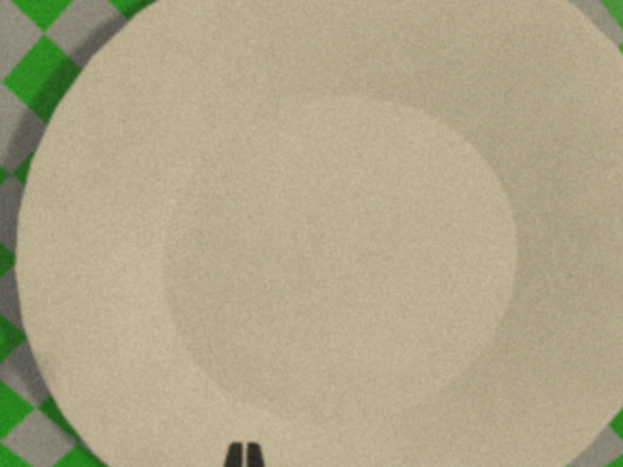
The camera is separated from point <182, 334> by 23.9 cm.
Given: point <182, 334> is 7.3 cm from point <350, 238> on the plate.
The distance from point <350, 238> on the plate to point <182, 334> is 7.3 cm.
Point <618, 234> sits 23.2 cm from the camera.
